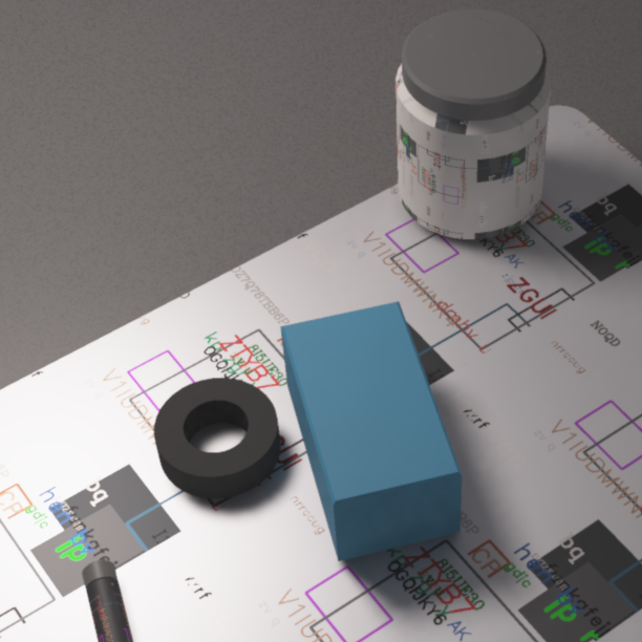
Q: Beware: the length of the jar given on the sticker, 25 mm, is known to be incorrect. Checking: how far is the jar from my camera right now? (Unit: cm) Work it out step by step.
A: True size ≈ 12.3 cm
Opposite edges: (473, 9), (473, 238)
Size in the image = 238 - 9 = 229 px
Focal length ≈ 1530 px
Distance from the camera = focal length × true size / size in the image = 1530 × 12.3 / 229 = 82.2 cm
